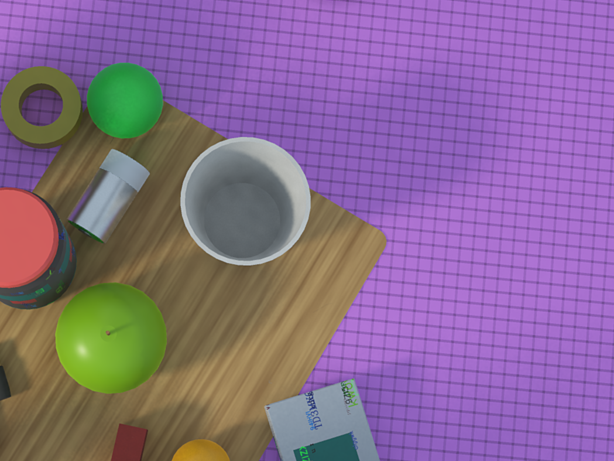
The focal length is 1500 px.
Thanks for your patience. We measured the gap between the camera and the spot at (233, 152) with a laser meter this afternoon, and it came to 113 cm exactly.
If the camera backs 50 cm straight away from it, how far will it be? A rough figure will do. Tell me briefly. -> That comes to 163 cm.
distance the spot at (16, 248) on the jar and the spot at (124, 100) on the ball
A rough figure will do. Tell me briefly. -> Straight line: 17 cm.
